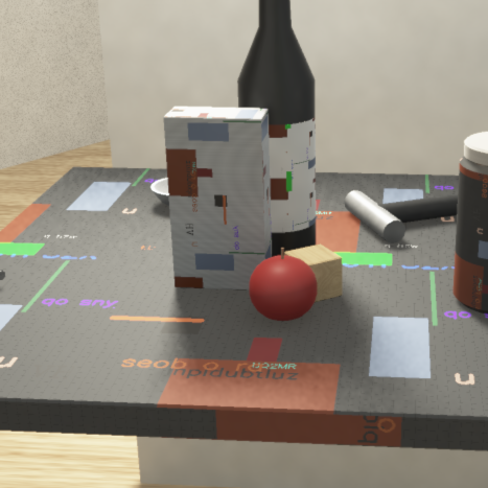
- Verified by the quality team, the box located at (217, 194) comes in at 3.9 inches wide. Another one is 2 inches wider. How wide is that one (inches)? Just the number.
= 5.9
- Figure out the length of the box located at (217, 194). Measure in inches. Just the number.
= 7.2
